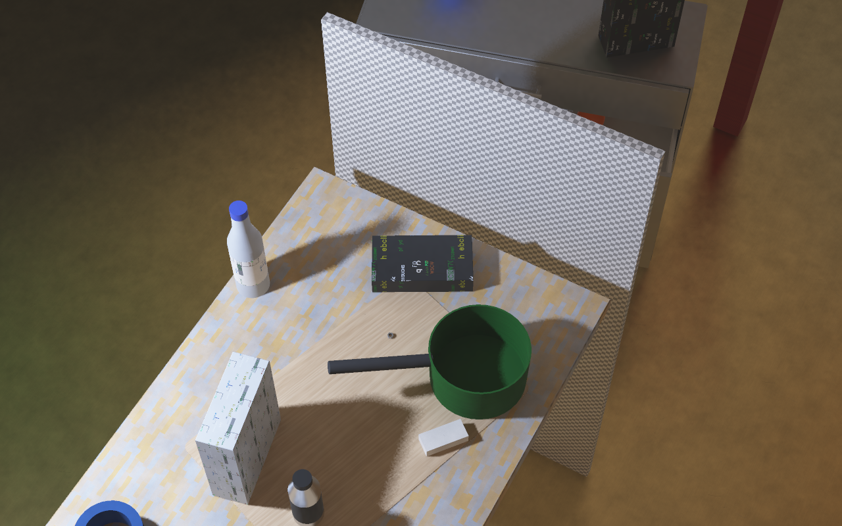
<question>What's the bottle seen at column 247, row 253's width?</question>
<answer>0.06 m</answer>
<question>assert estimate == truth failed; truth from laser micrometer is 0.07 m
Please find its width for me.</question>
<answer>0.07 m</answer>
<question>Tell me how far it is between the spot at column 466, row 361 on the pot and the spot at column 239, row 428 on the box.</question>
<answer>0.55 m</answer>
